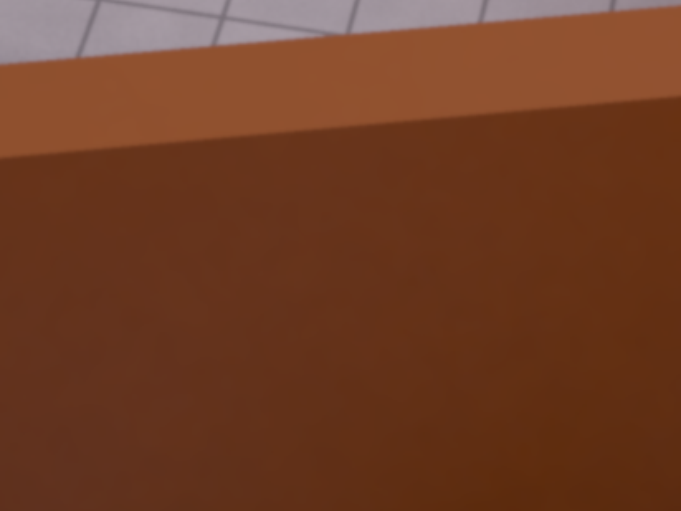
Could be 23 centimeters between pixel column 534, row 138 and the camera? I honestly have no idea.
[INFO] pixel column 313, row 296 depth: 29 centimeters
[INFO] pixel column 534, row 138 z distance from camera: 28 centimeters
